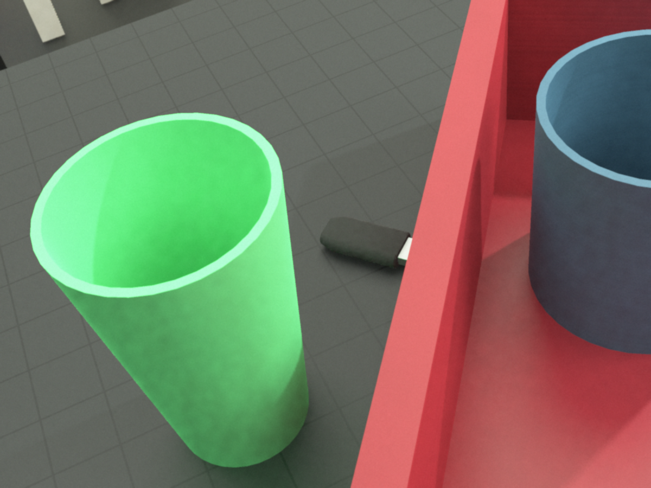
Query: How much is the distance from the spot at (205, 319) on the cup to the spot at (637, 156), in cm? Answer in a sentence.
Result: The distance is about 20 centimetres.
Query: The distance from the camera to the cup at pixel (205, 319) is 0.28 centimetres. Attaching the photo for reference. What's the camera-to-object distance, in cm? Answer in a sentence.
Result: 0.28 centimetres can't be right. It looks like about 23 centimetres.
